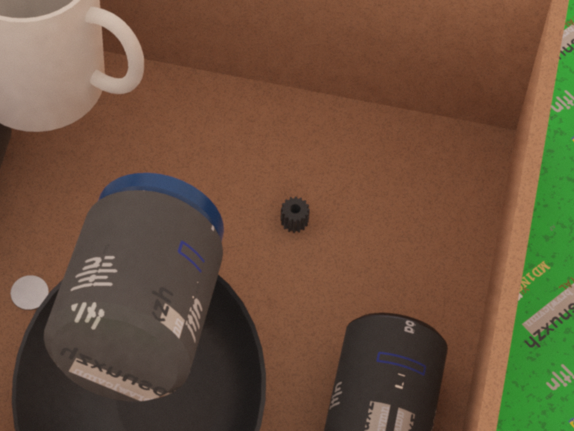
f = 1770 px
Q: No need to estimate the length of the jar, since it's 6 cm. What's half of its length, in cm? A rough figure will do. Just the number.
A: 3
